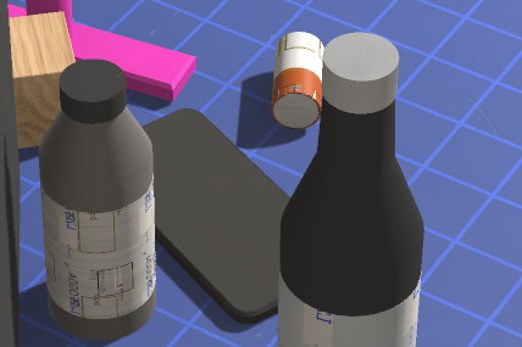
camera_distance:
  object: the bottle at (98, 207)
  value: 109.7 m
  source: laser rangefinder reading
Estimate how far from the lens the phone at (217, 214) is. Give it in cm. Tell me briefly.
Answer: Depth: 120.6 cm.
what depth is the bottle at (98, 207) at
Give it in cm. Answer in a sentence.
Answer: Roughly 109.7 cm. The 109.7 m figure must have the wrong number or unit.
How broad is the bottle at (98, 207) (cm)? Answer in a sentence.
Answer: I'd say 5.1 cm.
